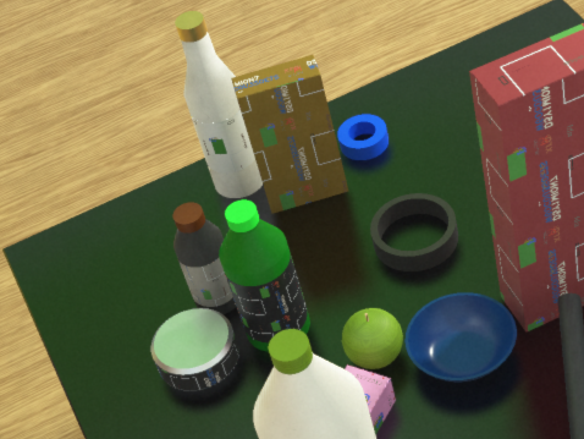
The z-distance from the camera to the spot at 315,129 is 1.5 metres.
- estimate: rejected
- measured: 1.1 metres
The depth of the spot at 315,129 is 1.1 metres.
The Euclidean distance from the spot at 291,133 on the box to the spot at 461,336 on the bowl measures 0.21 metres.
